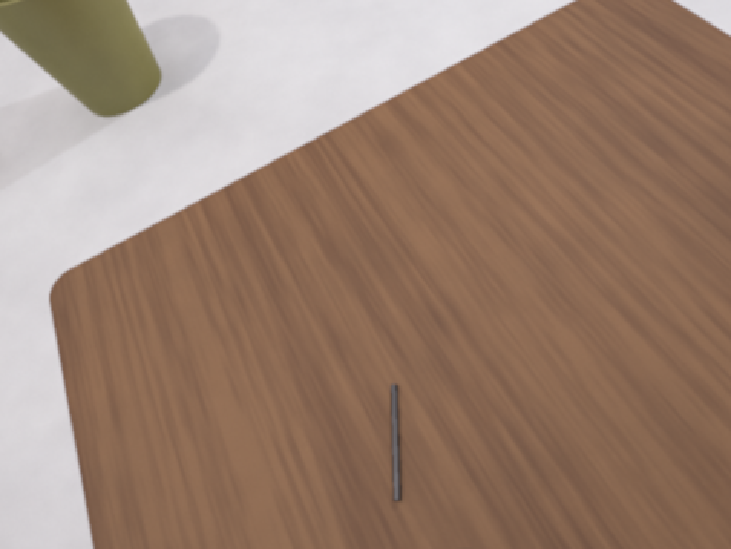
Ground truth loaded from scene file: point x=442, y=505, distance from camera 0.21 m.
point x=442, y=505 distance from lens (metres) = 0.21
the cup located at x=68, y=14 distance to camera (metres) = 0.32
